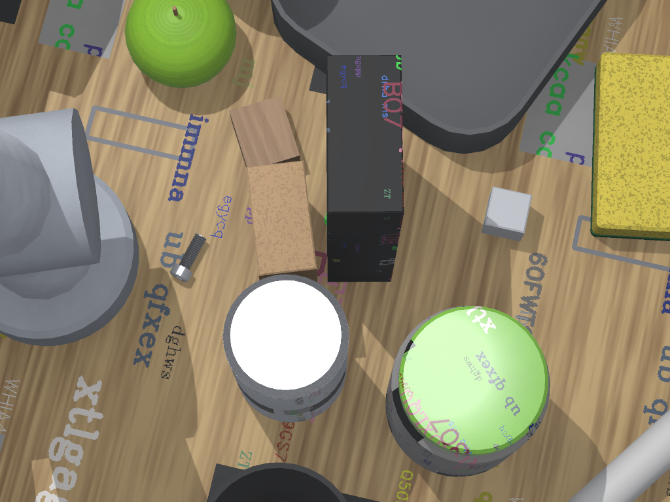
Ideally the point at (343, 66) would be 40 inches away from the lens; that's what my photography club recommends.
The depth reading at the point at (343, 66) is 32 inches.
